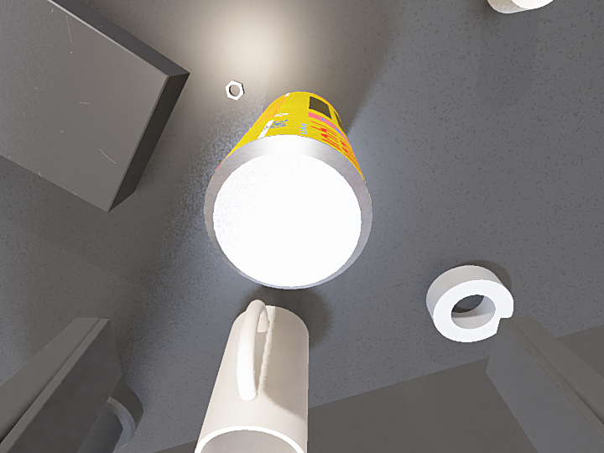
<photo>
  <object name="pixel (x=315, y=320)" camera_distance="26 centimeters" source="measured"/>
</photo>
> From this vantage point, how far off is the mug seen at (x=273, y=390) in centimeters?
around 19.4 cm
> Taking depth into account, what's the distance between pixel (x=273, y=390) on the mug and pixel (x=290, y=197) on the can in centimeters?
around 14 cm
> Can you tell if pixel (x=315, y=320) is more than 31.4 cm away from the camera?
no
